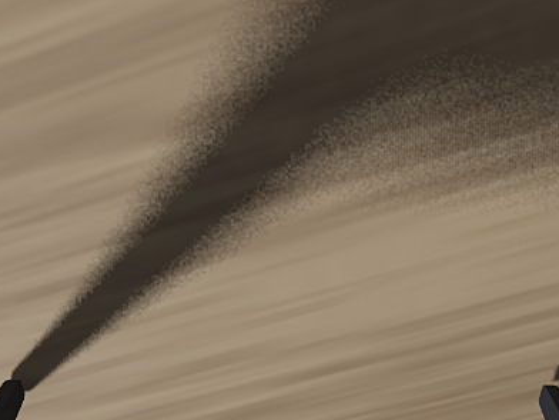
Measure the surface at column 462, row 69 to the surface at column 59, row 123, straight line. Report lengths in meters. 0.055
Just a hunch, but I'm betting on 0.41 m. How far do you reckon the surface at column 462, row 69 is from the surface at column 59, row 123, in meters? 0.055
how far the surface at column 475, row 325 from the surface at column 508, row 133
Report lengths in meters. 0.037
